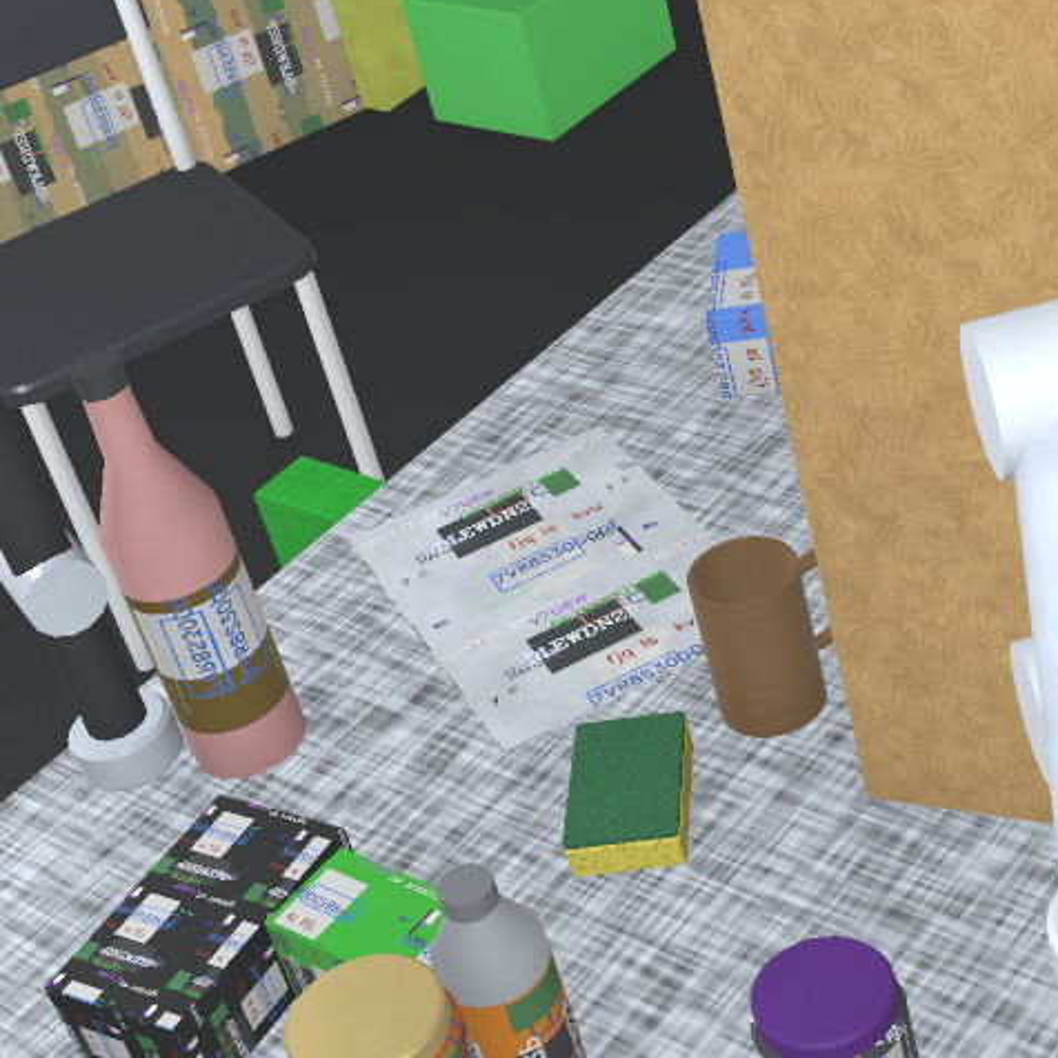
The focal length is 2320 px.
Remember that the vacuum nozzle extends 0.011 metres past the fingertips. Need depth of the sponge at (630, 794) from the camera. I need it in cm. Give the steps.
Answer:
Actual size ≈ 7.4 cm
Edges: (567, 794), (690, 794)
Size in pixels = 690 − 567 = 123 px
Depth = focal length × actual size ÷ size in pixels = 2320 × 7.4 ÷ 123 = 139.6 cm
